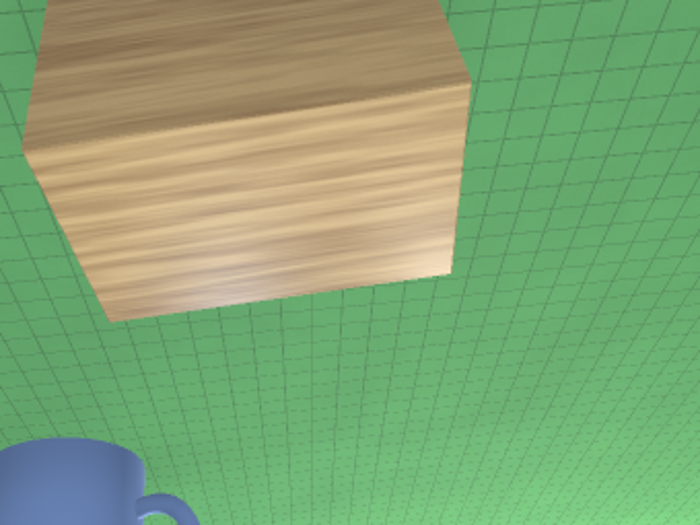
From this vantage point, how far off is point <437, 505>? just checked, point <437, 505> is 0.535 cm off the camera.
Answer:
Roughly 0.535 m. The 0.535 cm figure must have the wrong number or unit.
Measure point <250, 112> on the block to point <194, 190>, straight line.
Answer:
approximately 0.023 m
